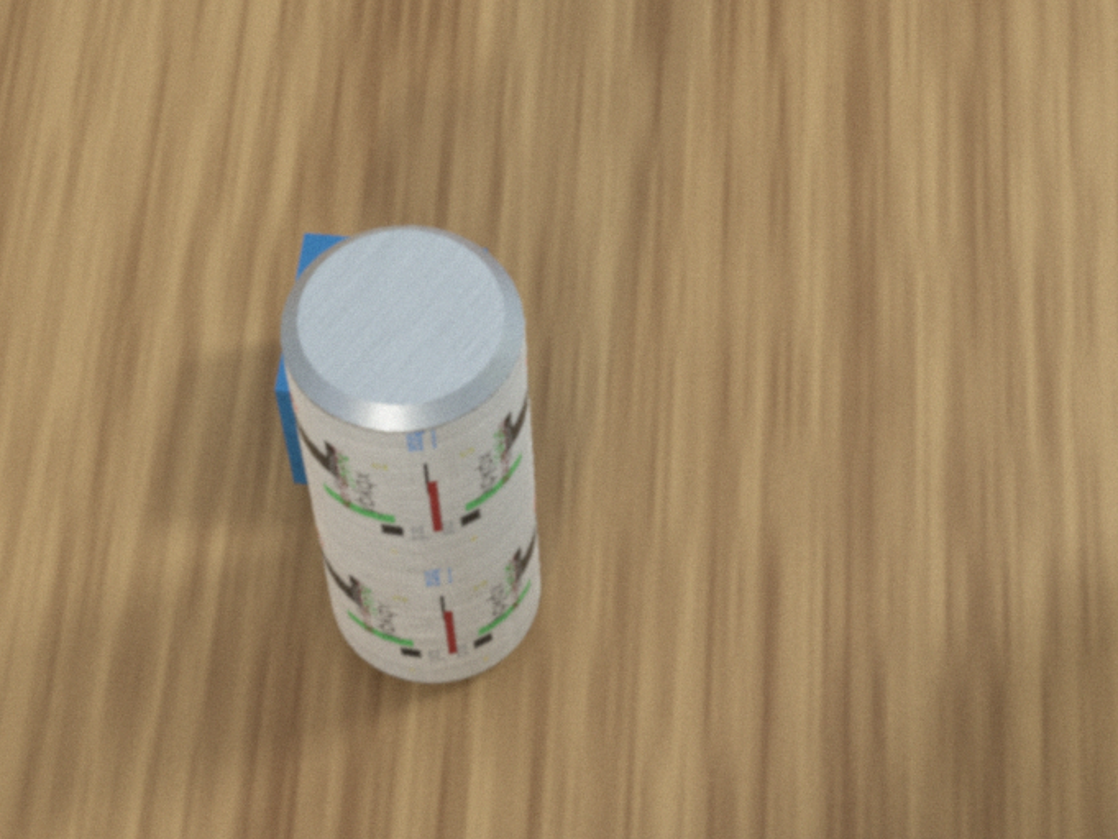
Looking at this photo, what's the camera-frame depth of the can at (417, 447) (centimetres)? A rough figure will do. around 64cm
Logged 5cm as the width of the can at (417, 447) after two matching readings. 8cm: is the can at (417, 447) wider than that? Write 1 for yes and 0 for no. 0
